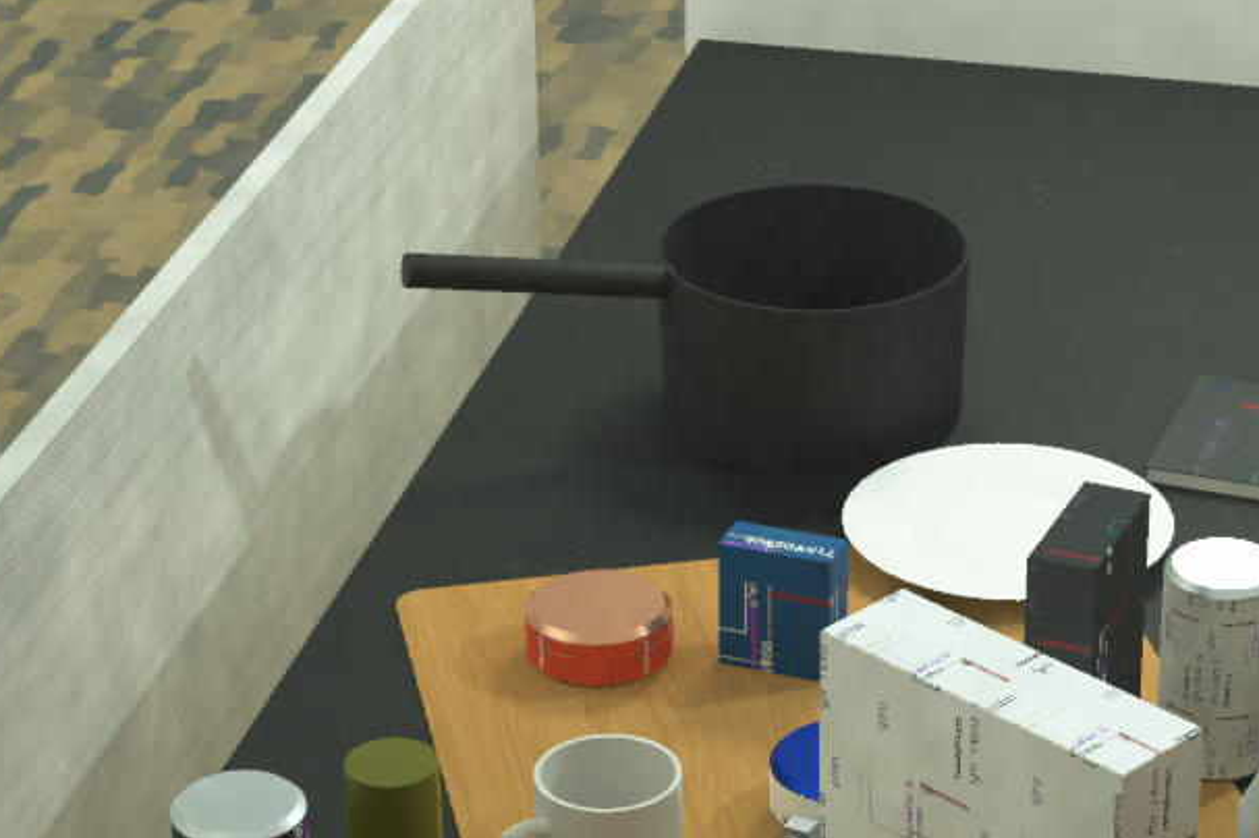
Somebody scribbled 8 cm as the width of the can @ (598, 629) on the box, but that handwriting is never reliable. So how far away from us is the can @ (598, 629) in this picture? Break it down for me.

Real size ≈ 8.3 cm
Endpoints: (525, 629), (670, 629)
Size in pixels = 670 - 525 = 145 px
Focal length ≈ 4000 px
Distance = focal length * real size / size in pixels = 4000 * 8.3 / 145 = 229.0 cm
